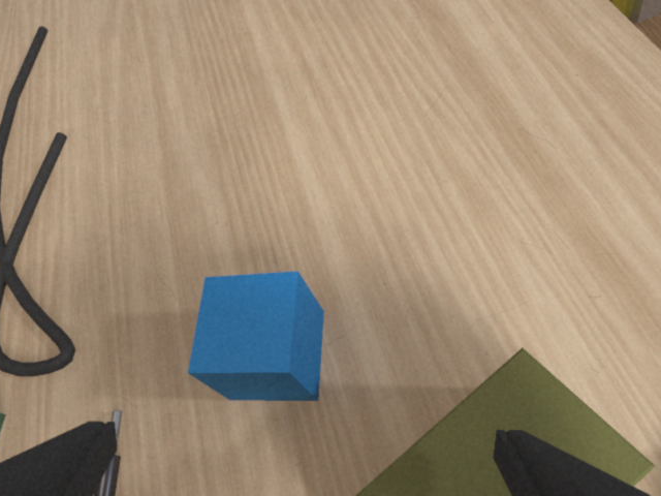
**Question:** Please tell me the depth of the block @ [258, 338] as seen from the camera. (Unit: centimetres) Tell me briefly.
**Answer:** 18.5 centimeters from the camera.

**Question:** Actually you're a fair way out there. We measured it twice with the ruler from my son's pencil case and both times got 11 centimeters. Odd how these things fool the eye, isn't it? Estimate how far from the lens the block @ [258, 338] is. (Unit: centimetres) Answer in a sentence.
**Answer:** That's 11 centimeters.

